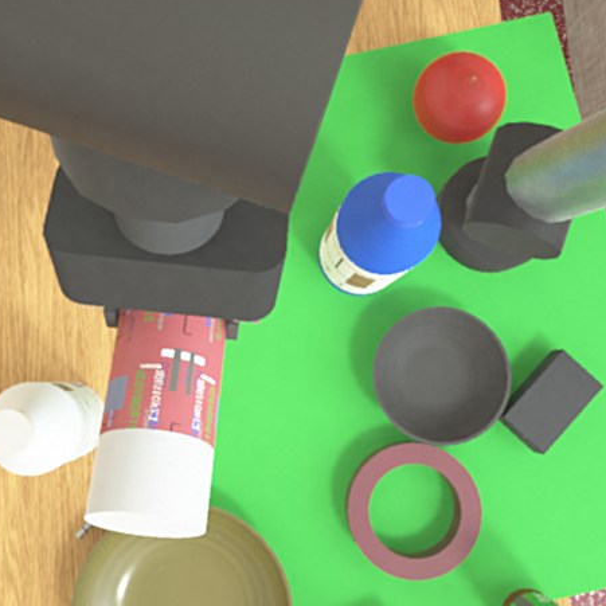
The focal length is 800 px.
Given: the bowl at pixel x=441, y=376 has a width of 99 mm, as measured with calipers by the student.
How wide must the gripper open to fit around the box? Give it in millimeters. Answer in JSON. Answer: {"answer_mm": 43}
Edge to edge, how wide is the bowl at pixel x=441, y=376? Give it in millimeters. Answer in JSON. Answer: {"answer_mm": 99}
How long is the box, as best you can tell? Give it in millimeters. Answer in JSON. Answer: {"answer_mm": 69}
